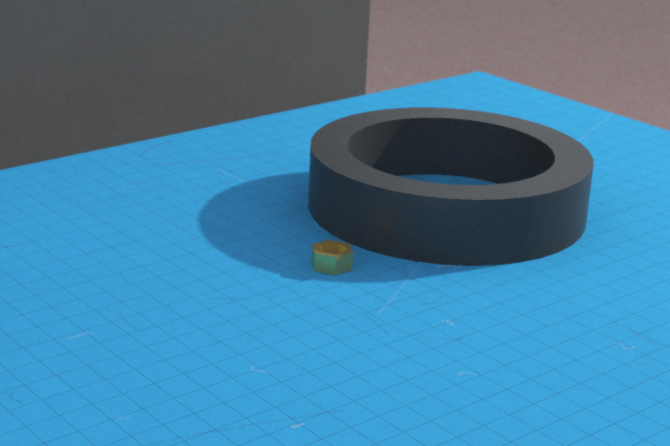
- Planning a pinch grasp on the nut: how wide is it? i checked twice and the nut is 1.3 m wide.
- I think there's been a mix-up: it looks like 1.3 cm, not 1.3 m.
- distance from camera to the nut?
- Approximately 42.4 cm.
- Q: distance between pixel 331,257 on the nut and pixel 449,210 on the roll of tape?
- Close to 4.3 cm.
